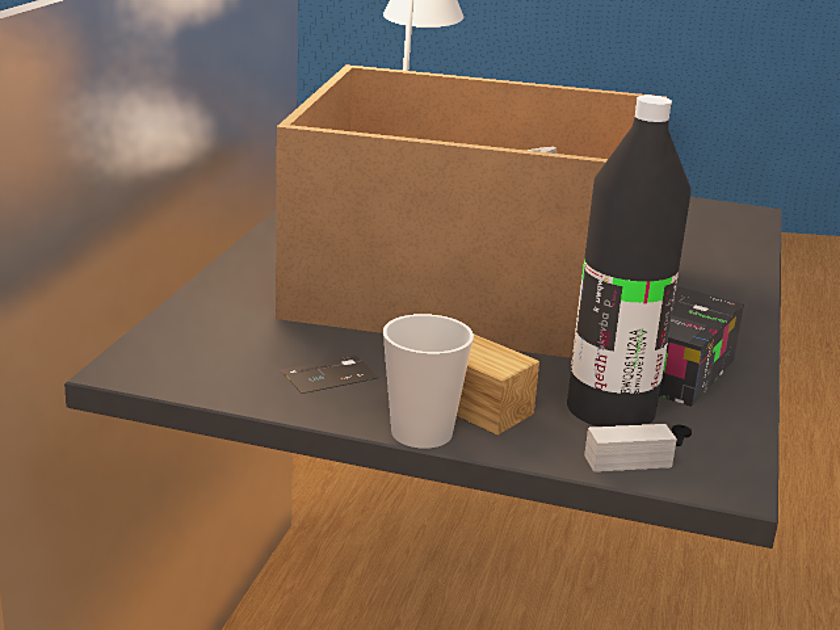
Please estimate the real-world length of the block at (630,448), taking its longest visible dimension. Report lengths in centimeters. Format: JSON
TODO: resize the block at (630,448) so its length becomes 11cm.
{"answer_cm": 8}

